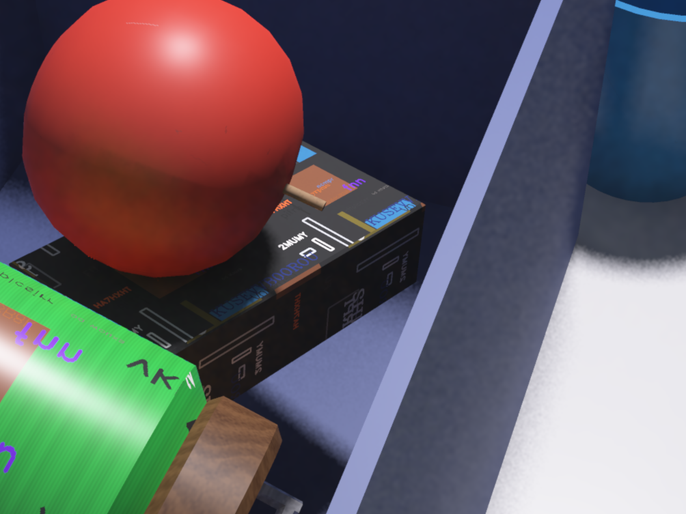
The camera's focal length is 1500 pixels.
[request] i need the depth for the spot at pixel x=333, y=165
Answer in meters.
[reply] 0.409 m
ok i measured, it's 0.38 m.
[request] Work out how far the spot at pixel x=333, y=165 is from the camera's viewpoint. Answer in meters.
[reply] 0.38 m
